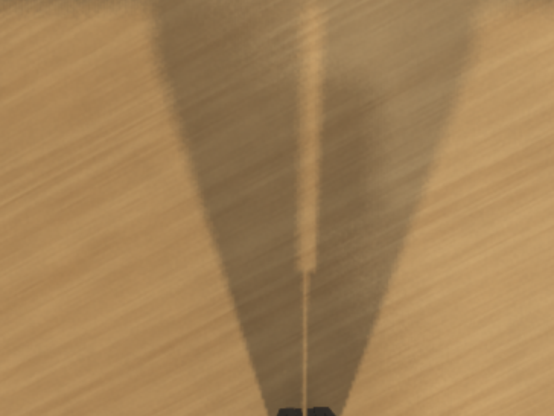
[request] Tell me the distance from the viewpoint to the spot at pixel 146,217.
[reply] 12.7 cm
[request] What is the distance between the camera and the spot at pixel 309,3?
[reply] 12 cm
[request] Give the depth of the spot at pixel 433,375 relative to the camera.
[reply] 13.5 cm
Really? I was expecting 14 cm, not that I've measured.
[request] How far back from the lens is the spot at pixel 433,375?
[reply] 13.5 cm
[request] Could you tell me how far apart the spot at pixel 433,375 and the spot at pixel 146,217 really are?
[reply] 6.6 cm
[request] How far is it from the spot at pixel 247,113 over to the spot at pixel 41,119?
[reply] 4 cm
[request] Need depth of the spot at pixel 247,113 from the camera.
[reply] 12.4 cm
